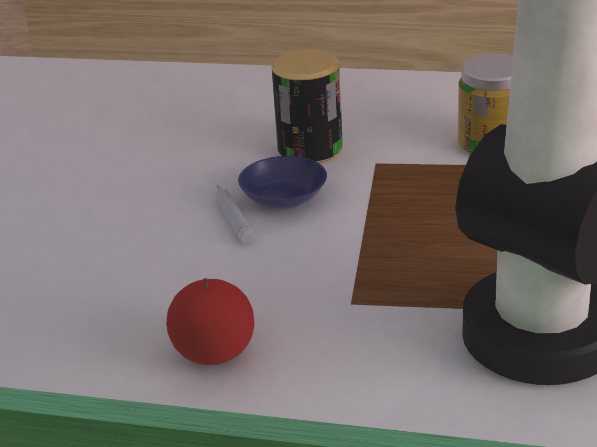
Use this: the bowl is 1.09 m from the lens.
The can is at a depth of 1.09 m.
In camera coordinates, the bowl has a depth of 1.09 m.
